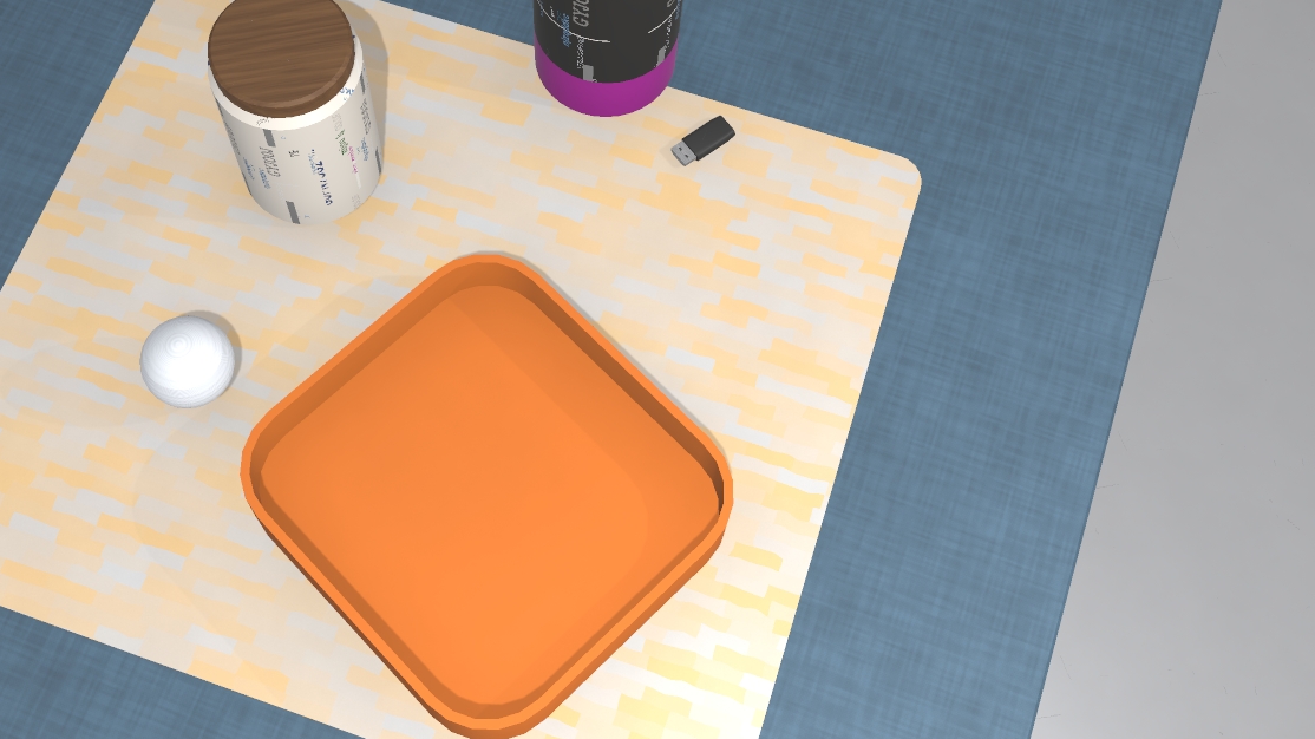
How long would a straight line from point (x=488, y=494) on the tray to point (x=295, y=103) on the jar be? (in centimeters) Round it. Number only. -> 24
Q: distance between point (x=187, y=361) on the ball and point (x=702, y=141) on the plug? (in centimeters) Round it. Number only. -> 33
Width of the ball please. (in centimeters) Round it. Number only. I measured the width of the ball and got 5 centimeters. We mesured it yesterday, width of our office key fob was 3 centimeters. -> 5
